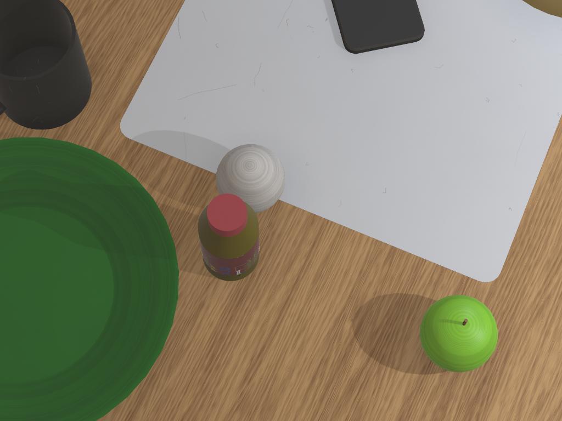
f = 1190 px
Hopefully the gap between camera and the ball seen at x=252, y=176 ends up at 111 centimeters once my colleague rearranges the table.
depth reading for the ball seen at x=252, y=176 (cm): 94
